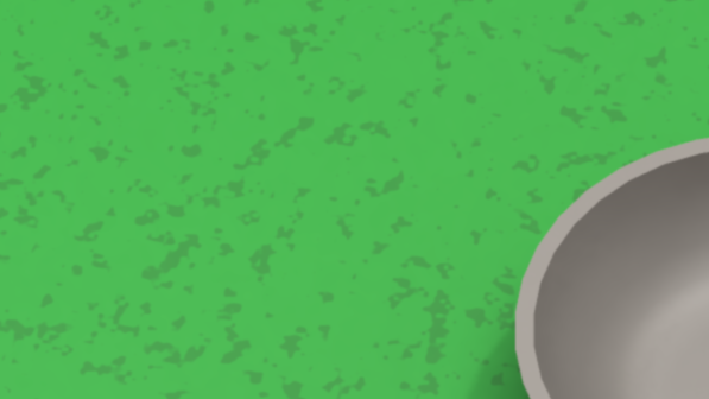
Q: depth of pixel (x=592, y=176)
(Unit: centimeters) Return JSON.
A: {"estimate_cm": 79.3}
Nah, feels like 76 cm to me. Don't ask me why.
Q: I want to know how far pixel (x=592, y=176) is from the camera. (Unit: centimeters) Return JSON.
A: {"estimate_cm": 79.3}
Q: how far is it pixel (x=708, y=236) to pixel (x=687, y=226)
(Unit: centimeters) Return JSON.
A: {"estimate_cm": 0.4}
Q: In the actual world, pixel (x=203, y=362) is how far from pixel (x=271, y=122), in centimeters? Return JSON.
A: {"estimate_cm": 5.3}
